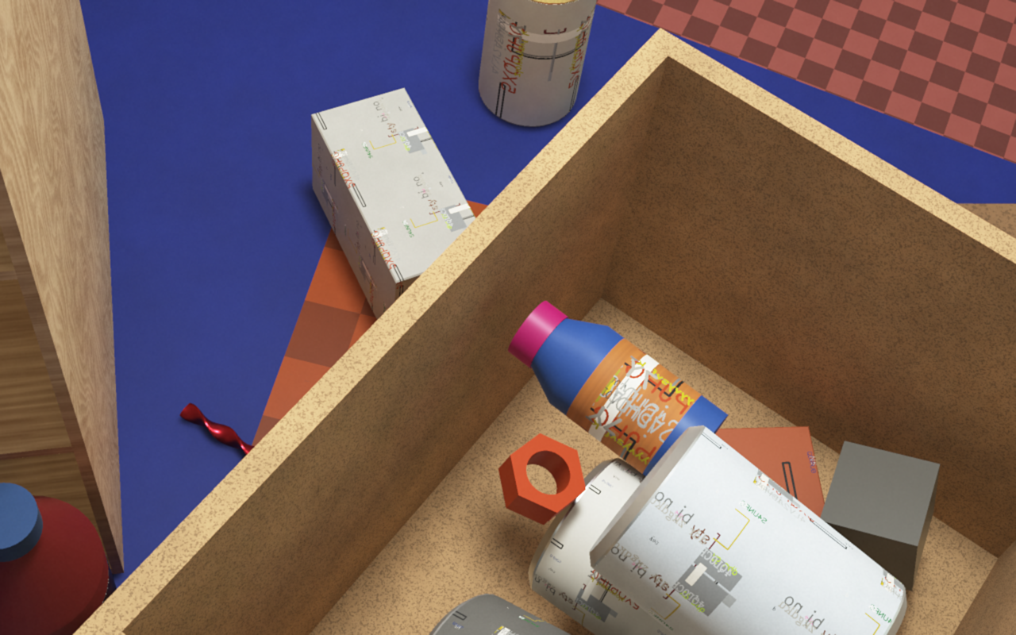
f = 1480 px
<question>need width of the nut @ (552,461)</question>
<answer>About 4 cm</answer>
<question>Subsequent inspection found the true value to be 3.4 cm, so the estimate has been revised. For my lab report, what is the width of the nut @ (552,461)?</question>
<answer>3.4 cm</answer>
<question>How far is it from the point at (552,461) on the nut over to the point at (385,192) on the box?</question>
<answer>About 21 cm</answer>
